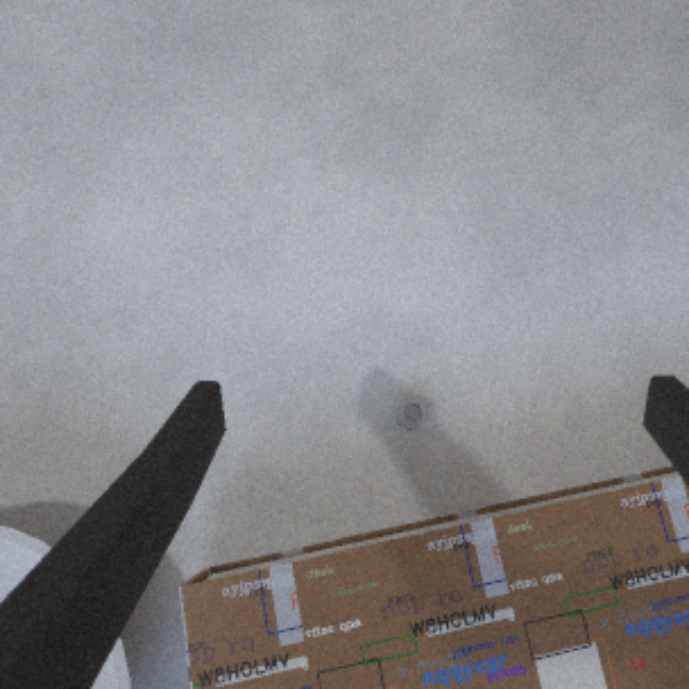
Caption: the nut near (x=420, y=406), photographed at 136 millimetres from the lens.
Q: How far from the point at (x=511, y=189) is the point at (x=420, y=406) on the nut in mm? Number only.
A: 60
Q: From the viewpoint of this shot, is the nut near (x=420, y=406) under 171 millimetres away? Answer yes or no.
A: Yes
